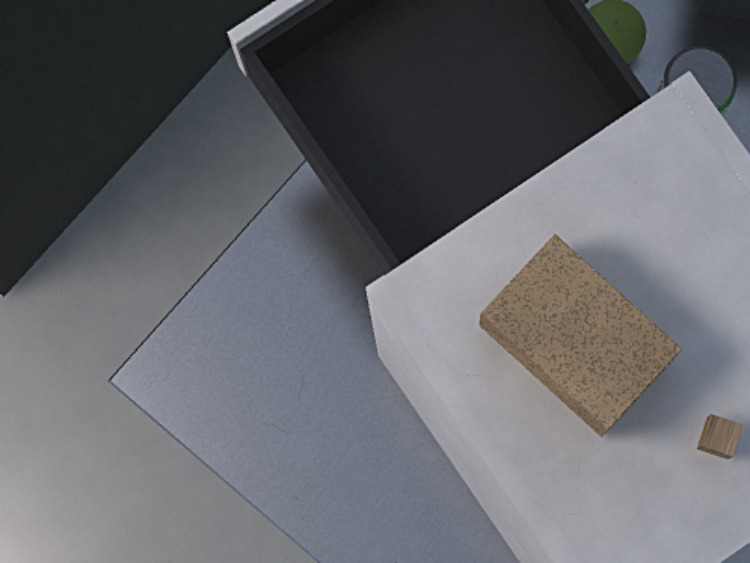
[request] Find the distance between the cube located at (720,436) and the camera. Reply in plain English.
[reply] The distance from the camera to the cube located at (720,436) is 1.46 metres.
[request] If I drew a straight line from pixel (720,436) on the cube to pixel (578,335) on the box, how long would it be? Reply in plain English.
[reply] Between pixel (720,436) on the cube and pixel (578,335) on the box, the distance is 0.13 metres.
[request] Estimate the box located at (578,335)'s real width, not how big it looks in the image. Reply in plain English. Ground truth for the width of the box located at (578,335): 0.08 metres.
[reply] The true width of the box located at (578,335) is 0.08 metres.
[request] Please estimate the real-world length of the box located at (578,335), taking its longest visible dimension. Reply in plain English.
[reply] The true length of the box located at (578,335), not its pixel size, is 0.12 metres.
